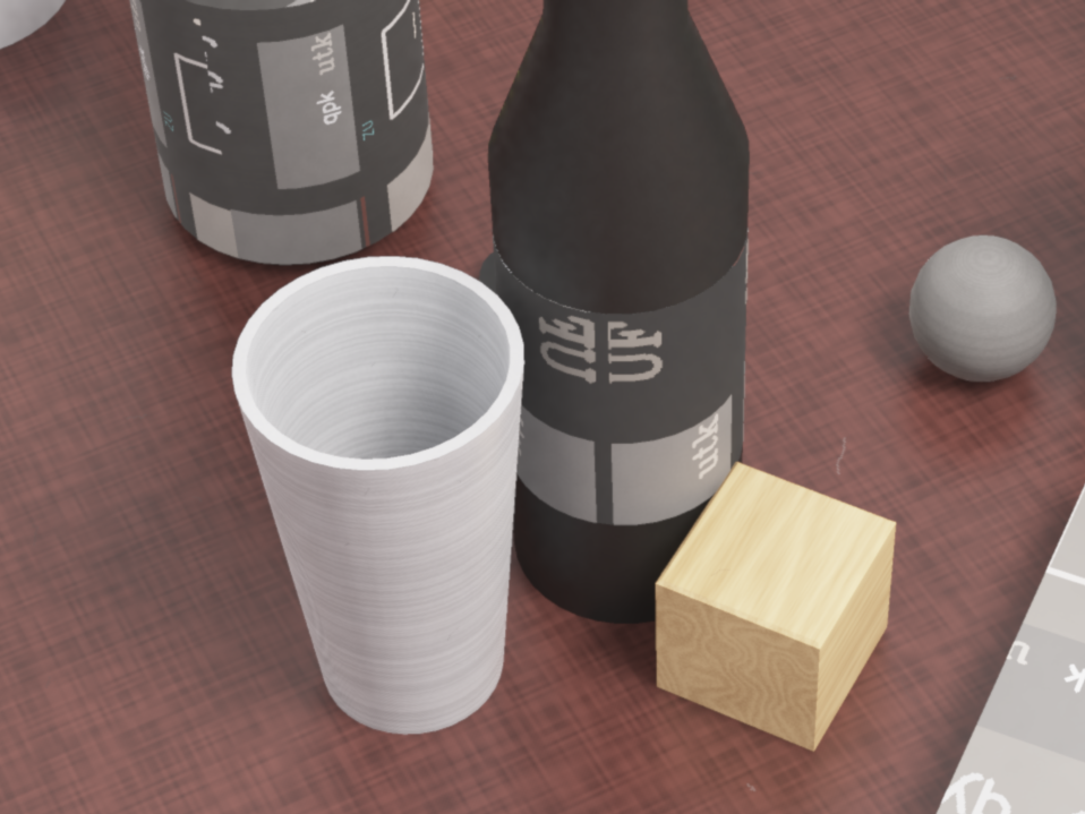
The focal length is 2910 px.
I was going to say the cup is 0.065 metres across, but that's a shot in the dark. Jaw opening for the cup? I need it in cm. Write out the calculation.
Depth ~ 66.7 cm
Edge pixels: (279, 530), (517, 456)
Apparent span = sqrt((517 - 279)**2 + (530 - 456)**2) = 249 px
True span = depth * apparent span / focal length = 66.7 * 249 / 2910 = 5.7 cm
